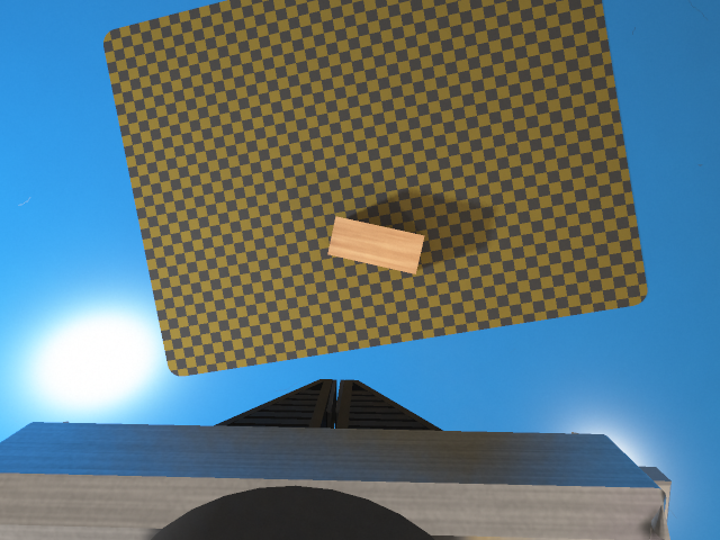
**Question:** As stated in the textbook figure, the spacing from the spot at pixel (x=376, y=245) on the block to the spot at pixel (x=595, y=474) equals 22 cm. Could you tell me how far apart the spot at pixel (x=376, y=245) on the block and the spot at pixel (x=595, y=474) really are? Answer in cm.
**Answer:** 22

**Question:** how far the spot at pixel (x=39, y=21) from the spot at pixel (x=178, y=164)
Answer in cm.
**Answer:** 12.9

